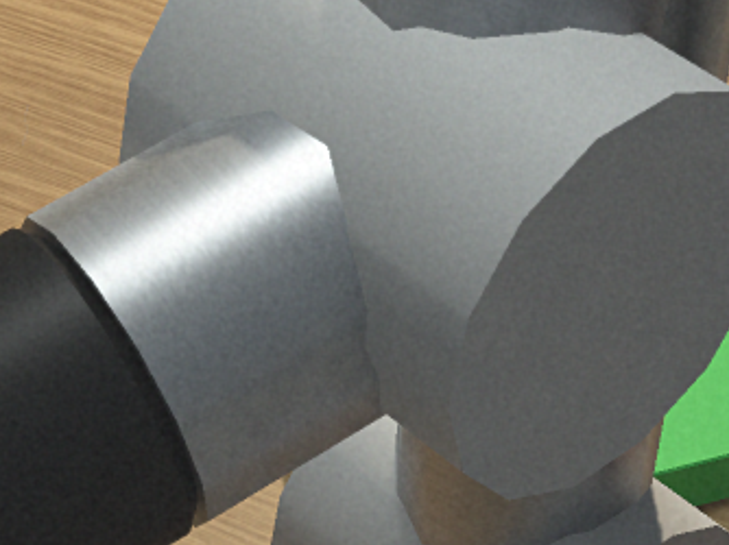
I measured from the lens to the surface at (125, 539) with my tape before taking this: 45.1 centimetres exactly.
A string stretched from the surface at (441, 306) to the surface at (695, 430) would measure 48.2 centimetres.
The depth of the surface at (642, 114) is 44.2 centimetres.
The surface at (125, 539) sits 45.1 centimetres from the camera.
